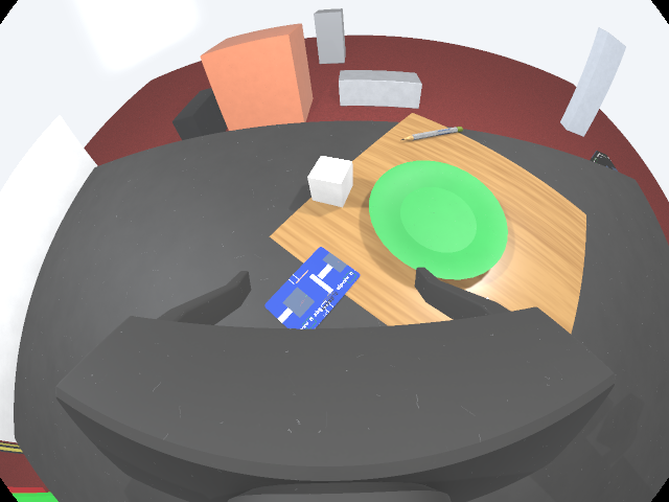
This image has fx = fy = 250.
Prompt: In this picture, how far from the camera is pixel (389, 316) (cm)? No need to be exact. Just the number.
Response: 22

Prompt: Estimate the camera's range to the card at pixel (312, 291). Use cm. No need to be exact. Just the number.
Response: 24

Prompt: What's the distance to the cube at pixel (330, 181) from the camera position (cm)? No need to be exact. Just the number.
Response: 26

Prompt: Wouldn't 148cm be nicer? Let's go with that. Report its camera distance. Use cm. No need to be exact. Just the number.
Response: 26

